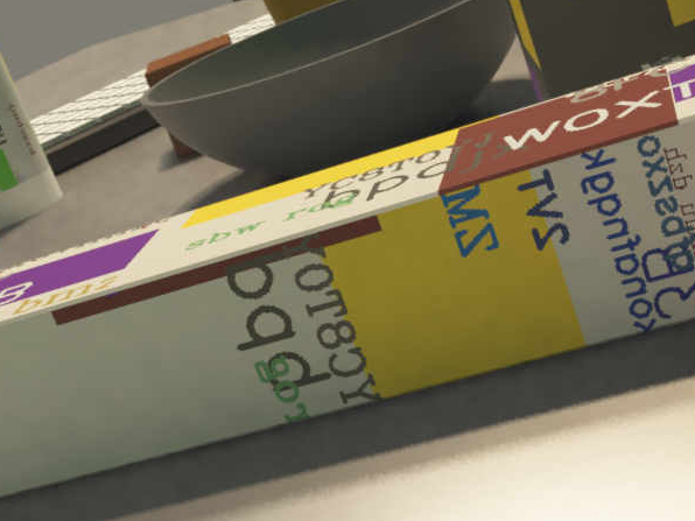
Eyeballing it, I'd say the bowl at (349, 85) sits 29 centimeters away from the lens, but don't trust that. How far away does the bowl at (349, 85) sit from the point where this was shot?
42.4 centimeters
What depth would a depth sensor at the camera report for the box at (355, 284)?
26.3 centimeters
